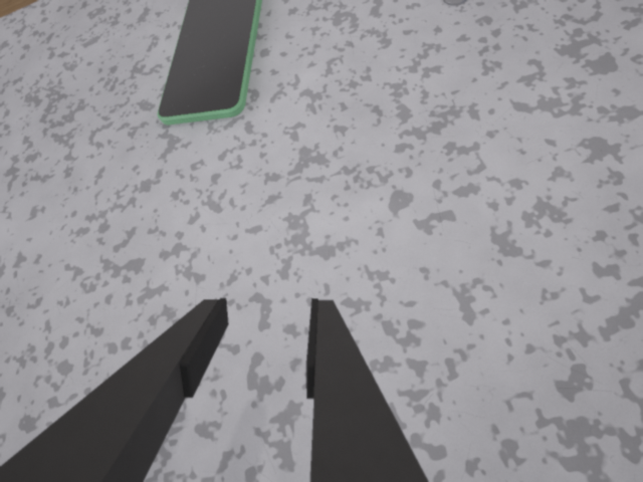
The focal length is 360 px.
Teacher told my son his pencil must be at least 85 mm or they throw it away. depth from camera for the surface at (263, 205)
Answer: 240 mm or so.
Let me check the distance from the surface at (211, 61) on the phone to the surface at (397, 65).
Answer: It comes to 149 mm.
